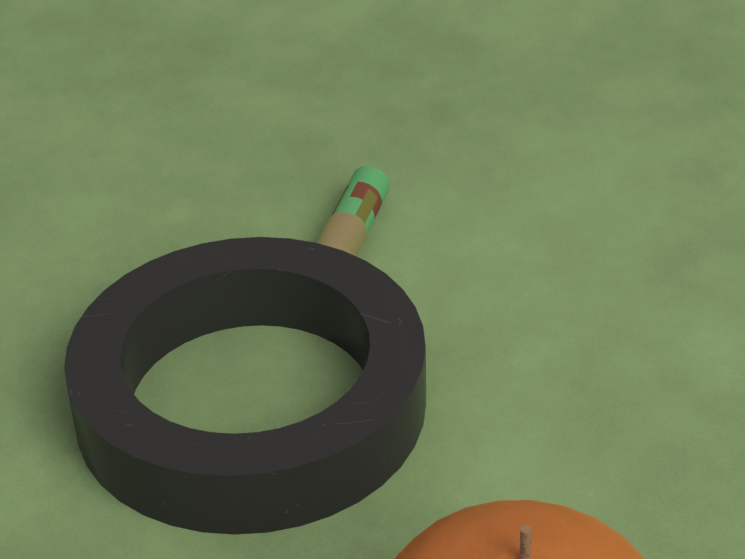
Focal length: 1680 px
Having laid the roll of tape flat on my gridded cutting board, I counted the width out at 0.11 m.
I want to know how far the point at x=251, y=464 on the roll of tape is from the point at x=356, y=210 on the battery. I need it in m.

About 0.141 m

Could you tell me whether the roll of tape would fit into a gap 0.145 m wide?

Yes

